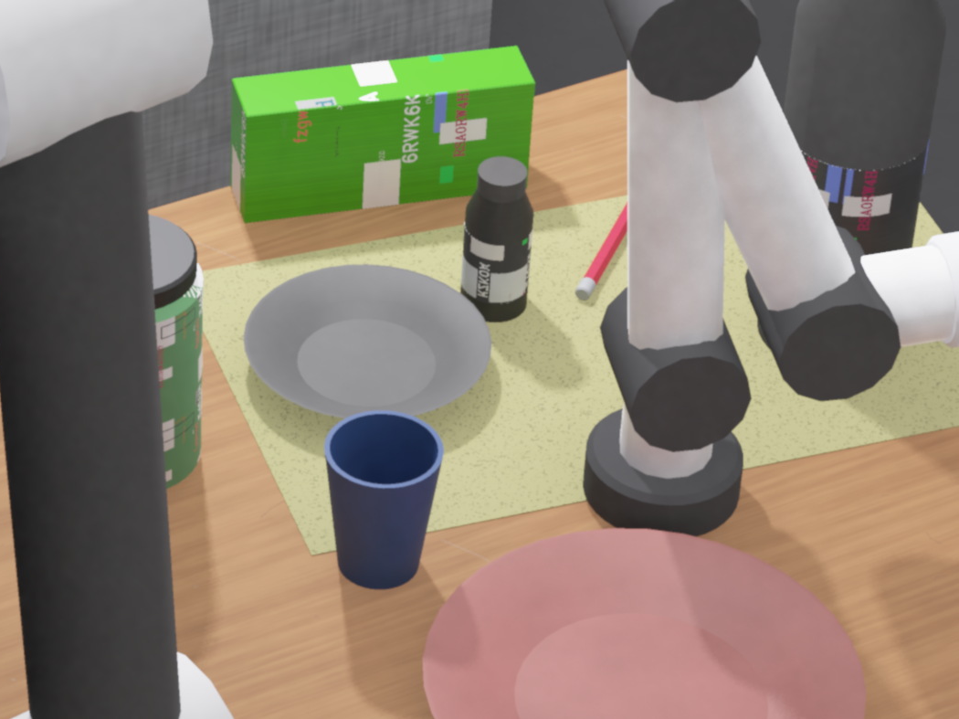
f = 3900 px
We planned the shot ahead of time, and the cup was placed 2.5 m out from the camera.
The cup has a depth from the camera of 2.5 m.
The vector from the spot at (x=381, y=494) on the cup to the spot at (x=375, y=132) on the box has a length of 0.43 m.
